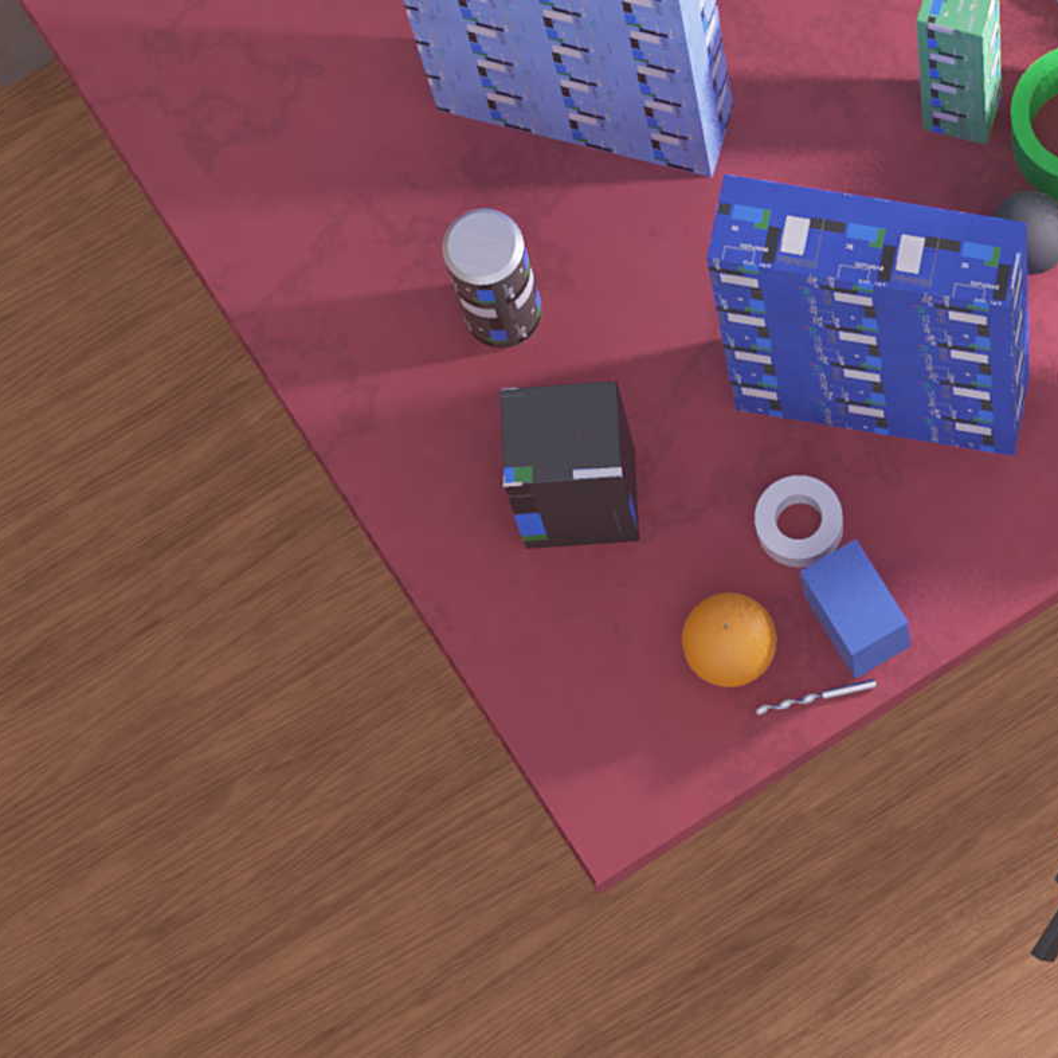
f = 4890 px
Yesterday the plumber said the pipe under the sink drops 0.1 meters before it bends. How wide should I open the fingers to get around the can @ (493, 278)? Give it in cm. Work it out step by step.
Depth ≈ 321.5 cm
Endpoints: (455, 291), (530, 266)
Size in the image = √((530 - 455)² + (291 - 266)²) = 79 px
Real size = depth · size in the image / focal length = 321.5 · 79 / 4890 = 5.2 cm
